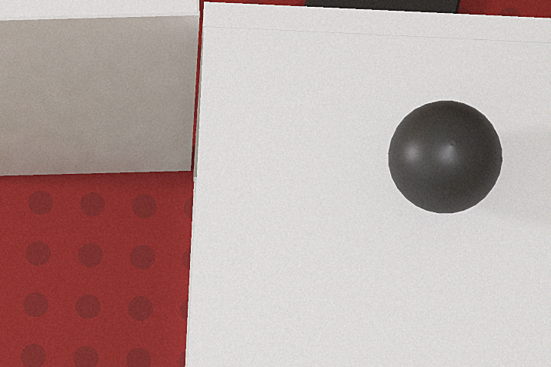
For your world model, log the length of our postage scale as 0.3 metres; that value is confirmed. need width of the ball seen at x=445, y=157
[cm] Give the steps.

Depth ≈ 82.7 cm
Edges: (388, 157), (502, 157)
Apparent span = 502 - 388 = 114 px
Focal length ≈ 2210 px
True span = depth · apparent span / focal length = 82.7 · 114 / 2210 = 4.3 cm
